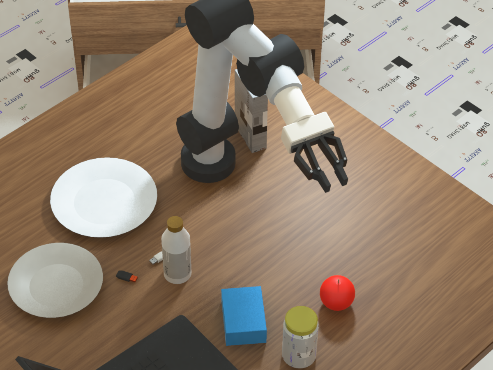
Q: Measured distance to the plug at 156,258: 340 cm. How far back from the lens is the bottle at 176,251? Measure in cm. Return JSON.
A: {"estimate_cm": 326}
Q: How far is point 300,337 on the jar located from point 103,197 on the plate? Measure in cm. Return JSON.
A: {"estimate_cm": 76}
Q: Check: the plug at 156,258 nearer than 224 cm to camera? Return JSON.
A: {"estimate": false}
